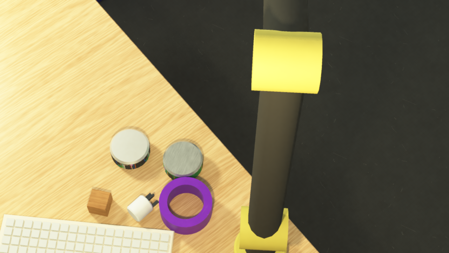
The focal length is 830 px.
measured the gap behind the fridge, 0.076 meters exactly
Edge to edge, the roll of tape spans 0.1 meters.
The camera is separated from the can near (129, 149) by 1.8 meters.
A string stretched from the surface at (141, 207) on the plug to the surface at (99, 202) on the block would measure 0.1 meters.
